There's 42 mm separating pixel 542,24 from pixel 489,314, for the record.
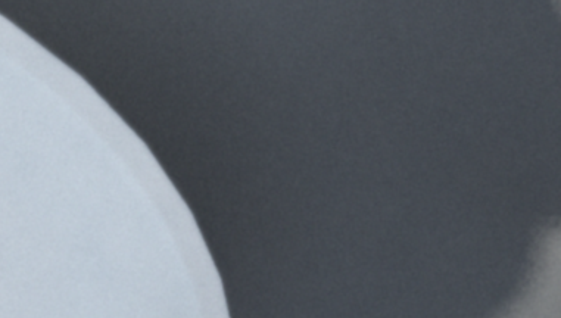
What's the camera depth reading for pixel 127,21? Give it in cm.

10.6

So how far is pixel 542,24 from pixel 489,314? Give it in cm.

4.2

